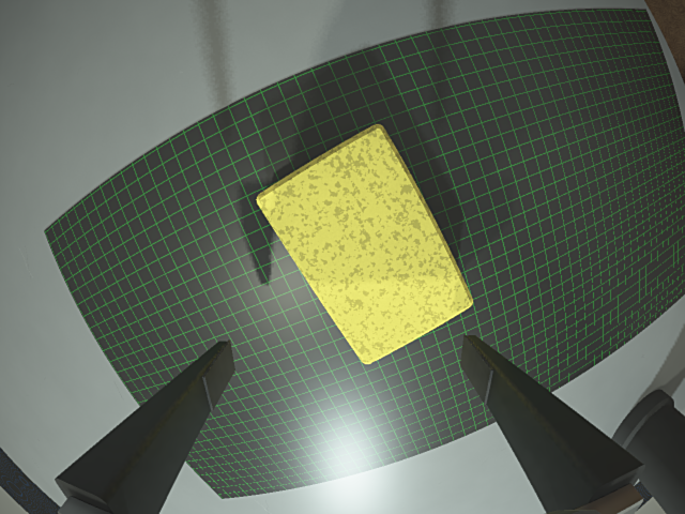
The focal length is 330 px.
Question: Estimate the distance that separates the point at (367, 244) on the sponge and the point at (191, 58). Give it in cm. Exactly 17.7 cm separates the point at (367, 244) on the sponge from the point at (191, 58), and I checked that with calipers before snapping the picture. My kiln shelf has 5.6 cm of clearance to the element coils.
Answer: 17.7 centimeters.

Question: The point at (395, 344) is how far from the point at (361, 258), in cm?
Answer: 6 centimeters.

